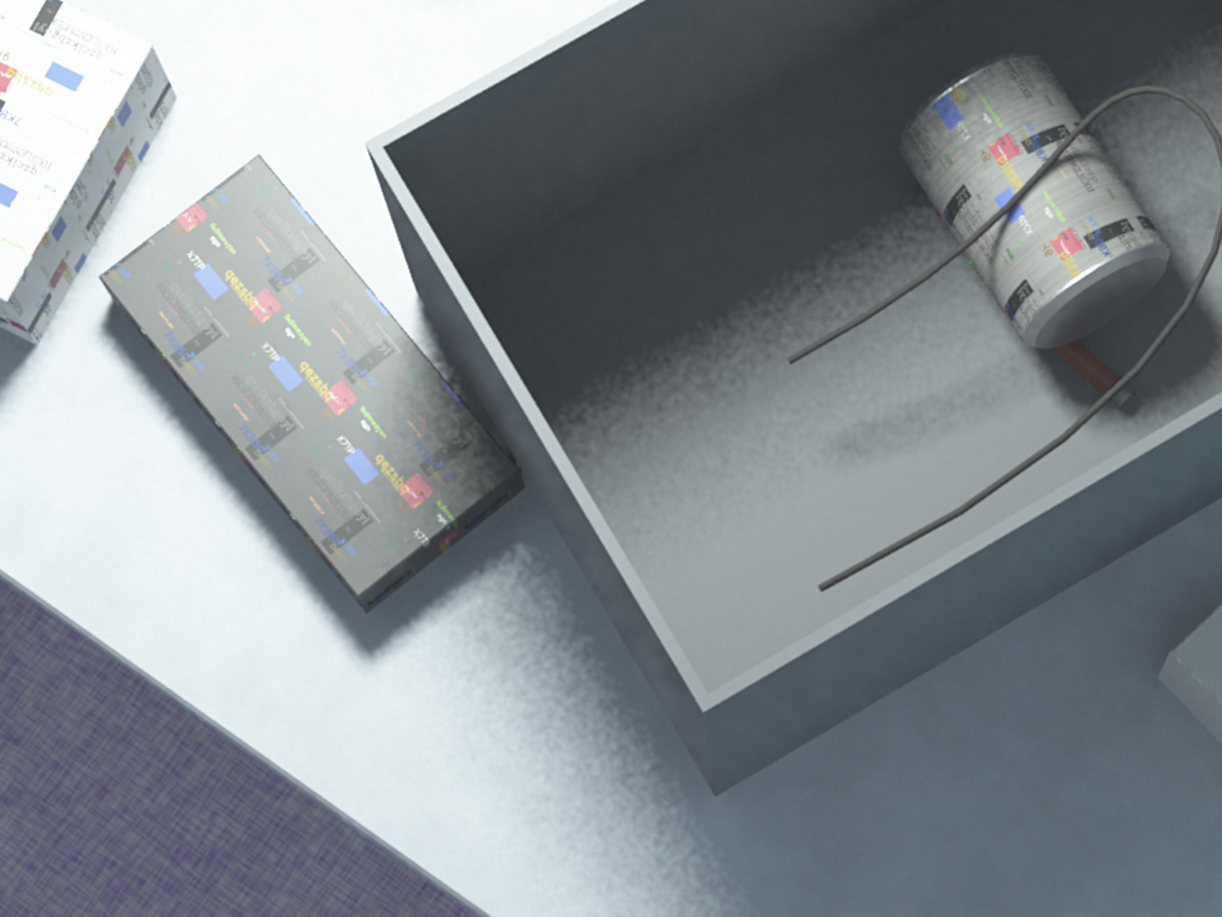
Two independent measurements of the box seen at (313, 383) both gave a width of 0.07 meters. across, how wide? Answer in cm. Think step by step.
True size ≈ 7.0 cm (given)
So the width is 7.0 cm.
